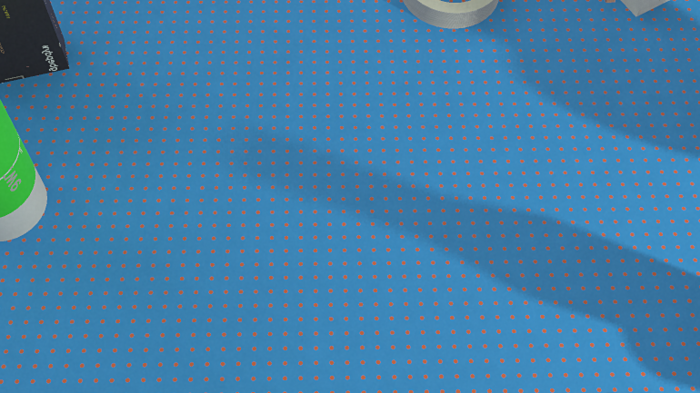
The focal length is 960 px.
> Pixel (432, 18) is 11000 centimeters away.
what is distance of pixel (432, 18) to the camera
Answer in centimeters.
It looks closer to 94.4 centimeters, so I'd double-check that 11000 centimeters.
